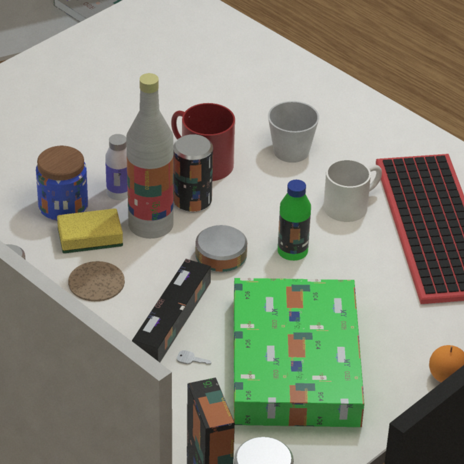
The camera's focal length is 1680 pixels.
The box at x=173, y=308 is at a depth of 2.61 meters.
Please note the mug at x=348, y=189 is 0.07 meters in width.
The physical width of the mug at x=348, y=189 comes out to 0.07 meters.
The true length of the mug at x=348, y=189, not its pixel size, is 0.1 meters.
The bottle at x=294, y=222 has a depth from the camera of 2.56 meters.
